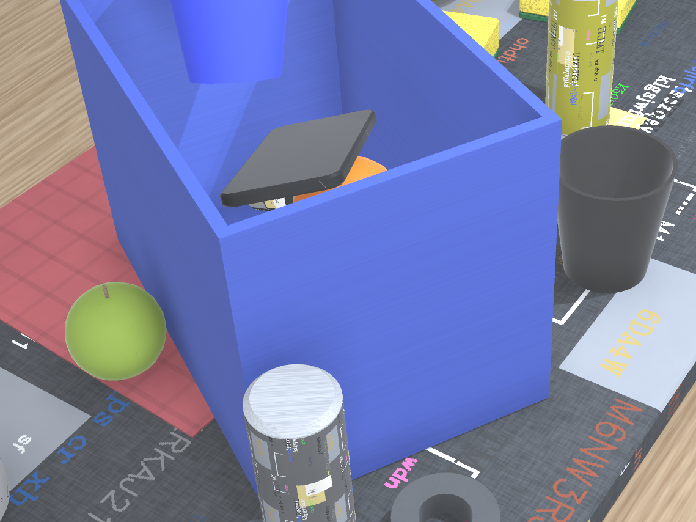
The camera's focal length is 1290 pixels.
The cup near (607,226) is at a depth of 34.1 in.
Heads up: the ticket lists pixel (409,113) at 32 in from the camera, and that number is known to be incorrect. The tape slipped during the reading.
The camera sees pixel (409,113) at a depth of 34.7 in.
